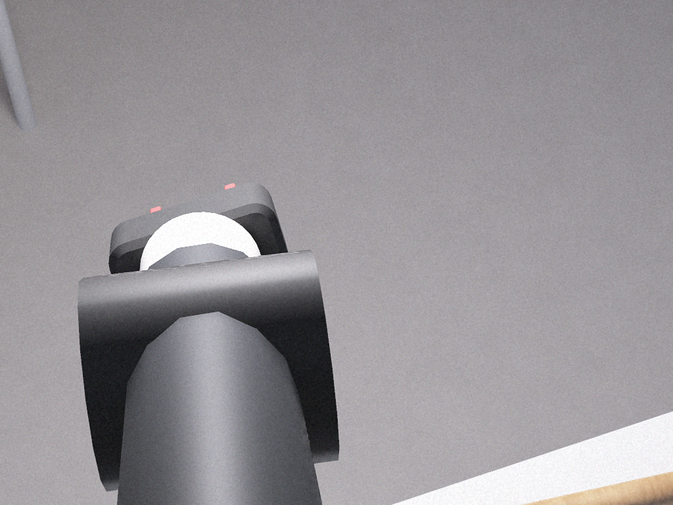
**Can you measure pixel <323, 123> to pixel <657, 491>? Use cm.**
134.4cm

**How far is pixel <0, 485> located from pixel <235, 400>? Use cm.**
154.8cm

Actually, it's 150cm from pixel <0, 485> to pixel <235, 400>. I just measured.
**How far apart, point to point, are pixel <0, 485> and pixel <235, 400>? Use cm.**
150cm

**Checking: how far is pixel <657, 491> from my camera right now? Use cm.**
106.1cm

